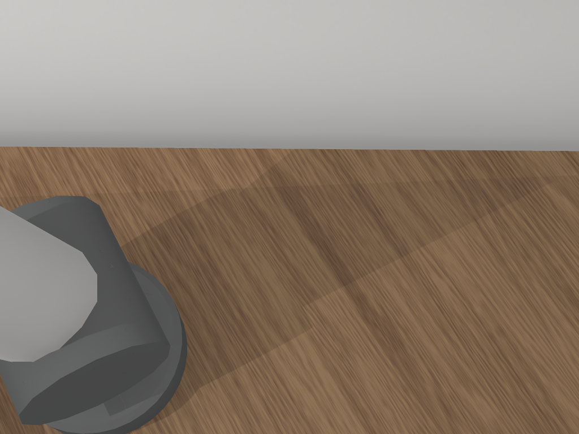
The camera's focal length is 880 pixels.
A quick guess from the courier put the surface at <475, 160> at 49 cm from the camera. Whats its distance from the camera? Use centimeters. 59.8
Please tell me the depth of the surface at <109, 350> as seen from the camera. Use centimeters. 41.1
